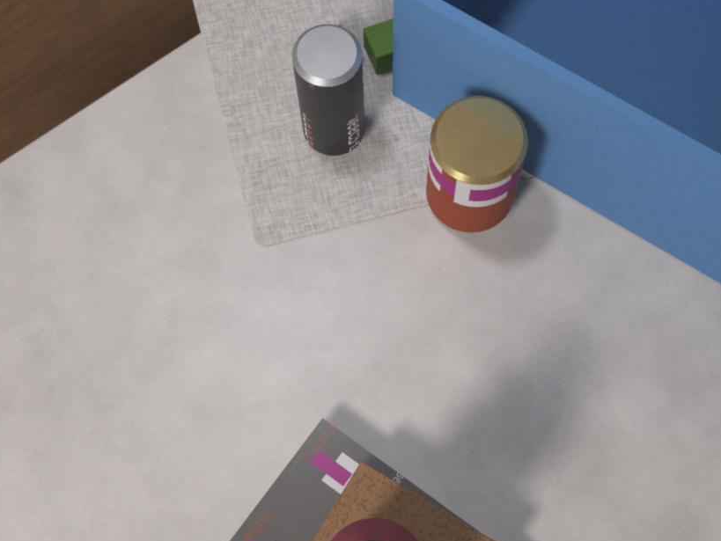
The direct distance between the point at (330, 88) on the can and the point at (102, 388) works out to 12 inches.
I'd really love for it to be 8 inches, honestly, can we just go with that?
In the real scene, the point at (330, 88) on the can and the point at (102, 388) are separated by 12 inches, point to point.
